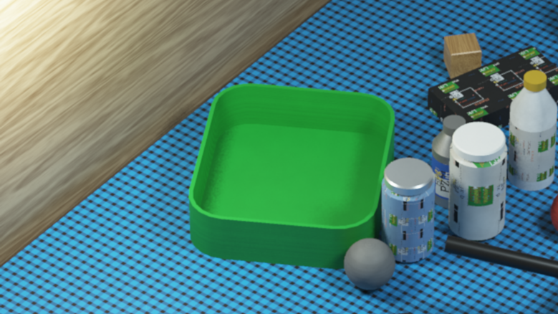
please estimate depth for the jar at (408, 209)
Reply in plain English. The range from the camera to the jar at (408, 209) is 4.78m.
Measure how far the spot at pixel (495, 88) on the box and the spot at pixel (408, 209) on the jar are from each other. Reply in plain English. Measured in 3D, the distance from the spot at pixel (495, 88) on the box to the spot at pixel (408, 209) on the jar is 0.36m.
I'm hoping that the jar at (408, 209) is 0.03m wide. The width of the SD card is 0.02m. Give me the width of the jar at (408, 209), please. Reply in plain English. The jar at (408, 209) has a width of 0.07m.
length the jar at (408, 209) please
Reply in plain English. Along its longest axis, the jar at (408, 209) measures 0.14m.
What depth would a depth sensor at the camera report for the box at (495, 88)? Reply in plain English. Along the camera's viewing axis, the box at (495, 88) is 5.07m out.
